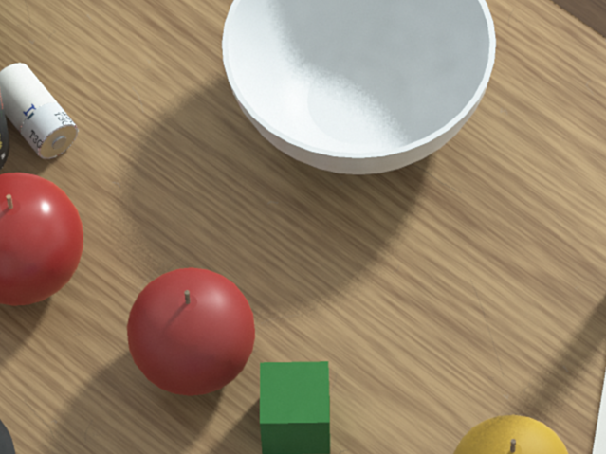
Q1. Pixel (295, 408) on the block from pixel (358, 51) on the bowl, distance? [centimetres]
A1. 24 cm

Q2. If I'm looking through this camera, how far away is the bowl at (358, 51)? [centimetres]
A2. 184 cm

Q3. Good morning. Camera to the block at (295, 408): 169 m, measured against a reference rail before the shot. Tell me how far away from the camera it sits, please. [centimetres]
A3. That 169 m doesn't fit this picture. I'd estimate 169 cm.

